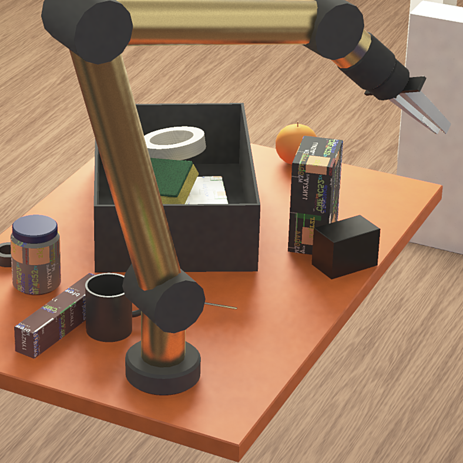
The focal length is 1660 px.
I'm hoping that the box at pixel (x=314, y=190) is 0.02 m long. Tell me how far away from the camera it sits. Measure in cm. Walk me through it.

Real size ≈ 18.9 cm
Edges: (310, 254), (318, 138)
Size in pixels = √((318 − 310)² + (254 − 138)²) = 116 px
Depth = focal length × real size / size in pixels = 1660 × 18.9 / 116 = 270.5 cm
